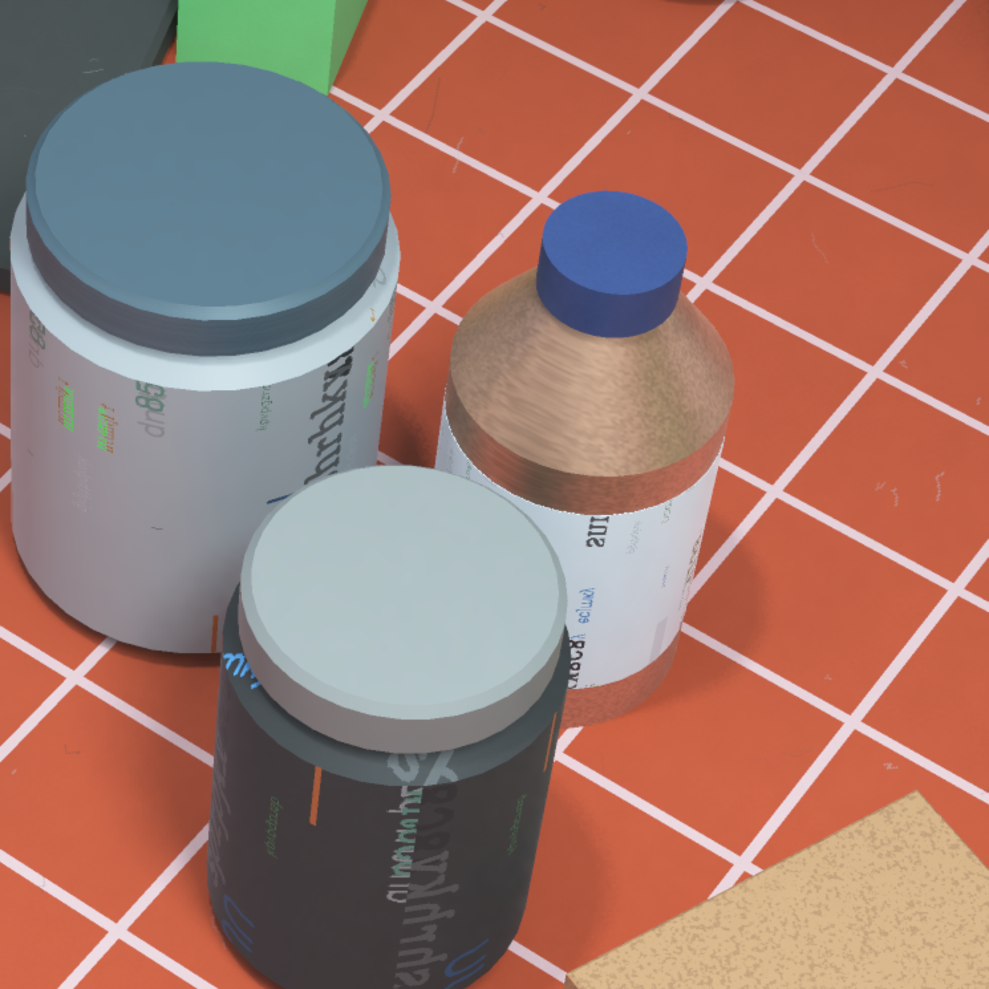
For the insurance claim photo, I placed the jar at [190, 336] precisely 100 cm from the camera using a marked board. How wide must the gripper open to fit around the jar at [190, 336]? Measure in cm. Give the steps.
Depth: about 100.0 cm (as stated)
Opposite edges: (11, 357), (388, 357)
Apparent size = 388 - 11 = 377 px
Focal length: about 3610 px
Physical size = depth * apparent size / focal length = 100.0 * 377 / 3610 = 10.4 cm
